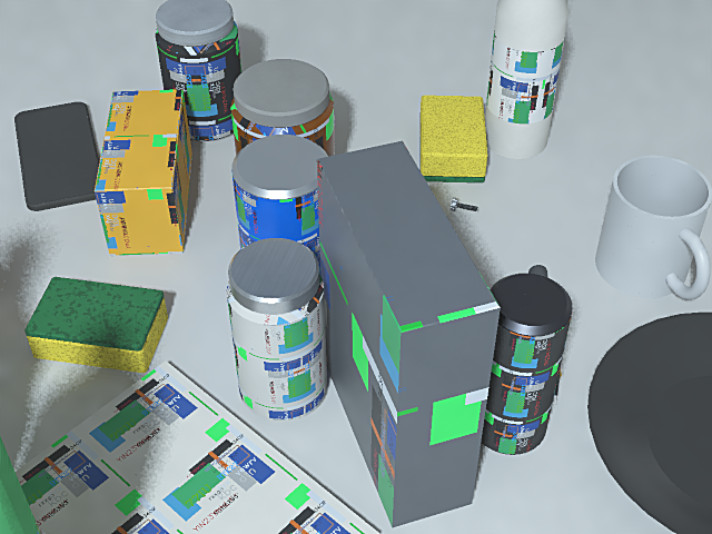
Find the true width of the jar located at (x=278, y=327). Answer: 6.1 cm
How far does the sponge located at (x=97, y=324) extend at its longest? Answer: 9.5 cm
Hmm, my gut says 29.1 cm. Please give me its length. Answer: 9.5 cm
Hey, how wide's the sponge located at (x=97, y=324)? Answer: 6.4 cm
